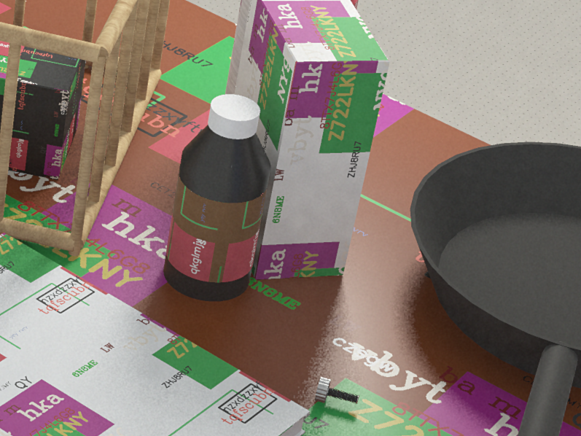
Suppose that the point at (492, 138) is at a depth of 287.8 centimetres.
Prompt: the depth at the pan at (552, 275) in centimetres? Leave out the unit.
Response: 139.2

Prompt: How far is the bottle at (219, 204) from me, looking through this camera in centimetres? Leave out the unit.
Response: 127.2

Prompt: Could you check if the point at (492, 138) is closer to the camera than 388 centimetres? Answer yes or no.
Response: yes

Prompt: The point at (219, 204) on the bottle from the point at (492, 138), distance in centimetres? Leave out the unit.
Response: 164.1

